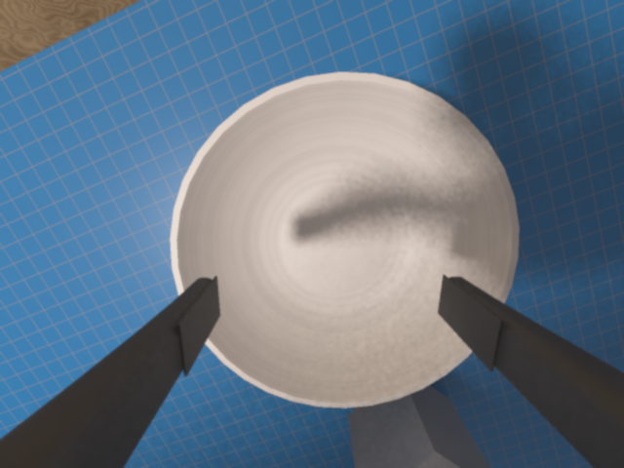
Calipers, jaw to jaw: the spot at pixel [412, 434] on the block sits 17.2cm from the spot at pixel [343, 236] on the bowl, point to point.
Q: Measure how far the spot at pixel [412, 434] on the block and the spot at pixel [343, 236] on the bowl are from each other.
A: 17.2cm
